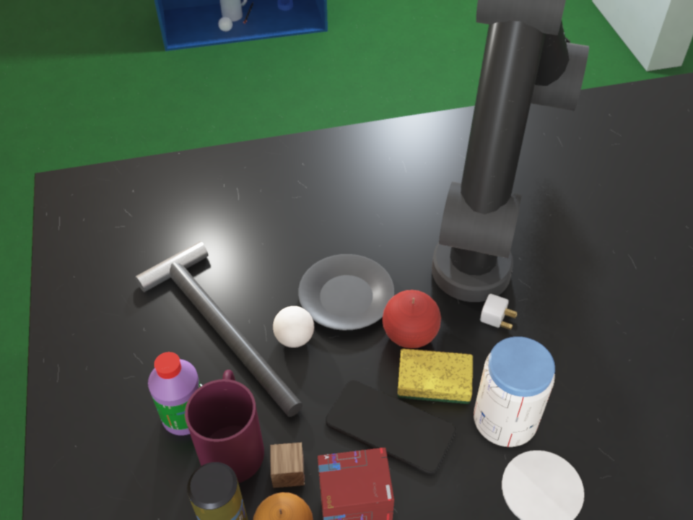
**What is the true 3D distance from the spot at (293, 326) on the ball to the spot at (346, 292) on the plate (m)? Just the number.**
0.128

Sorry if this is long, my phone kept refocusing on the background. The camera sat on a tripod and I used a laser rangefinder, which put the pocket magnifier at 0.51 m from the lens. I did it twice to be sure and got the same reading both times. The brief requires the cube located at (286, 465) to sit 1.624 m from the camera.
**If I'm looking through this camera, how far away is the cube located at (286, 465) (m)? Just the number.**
0.951

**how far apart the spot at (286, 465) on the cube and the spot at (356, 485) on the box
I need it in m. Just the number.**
0.132

